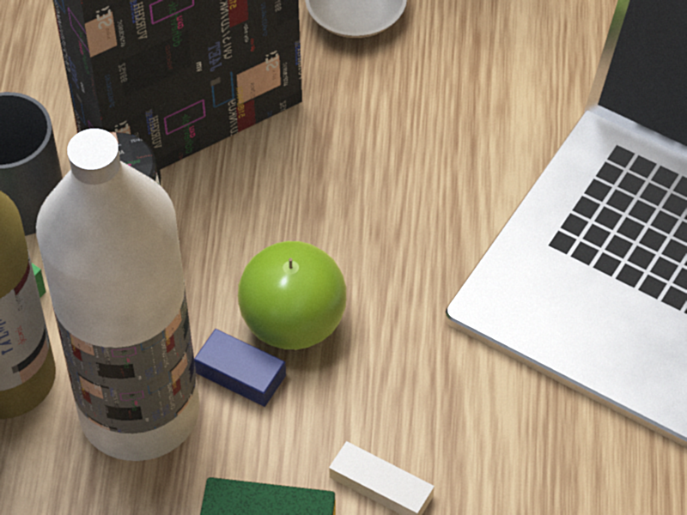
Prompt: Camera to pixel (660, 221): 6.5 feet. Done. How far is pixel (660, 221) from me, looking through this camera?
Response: 6.5 feet

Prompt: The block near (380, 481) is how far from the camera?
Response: 6 feet

